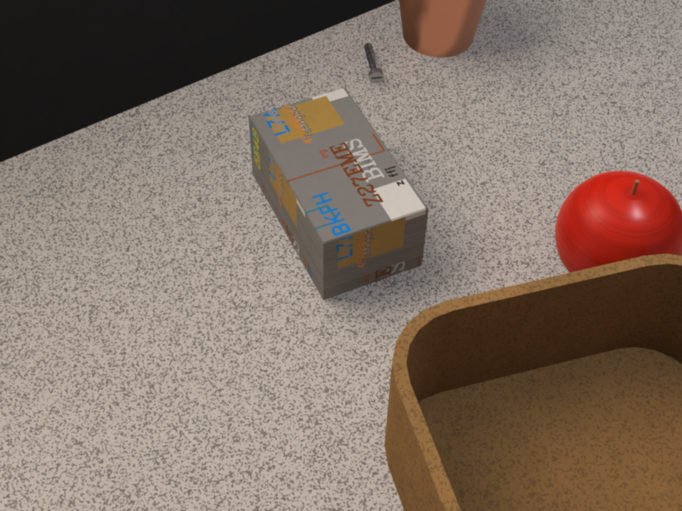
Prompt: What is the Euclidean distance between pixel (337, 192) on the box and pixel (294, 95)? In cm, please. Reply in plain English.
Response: It's about 16 centimetres.

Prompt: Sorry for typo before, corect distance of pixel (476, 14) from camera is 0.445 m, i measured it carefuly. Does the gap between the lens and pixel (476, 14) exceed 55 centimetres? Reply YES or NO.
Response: NO

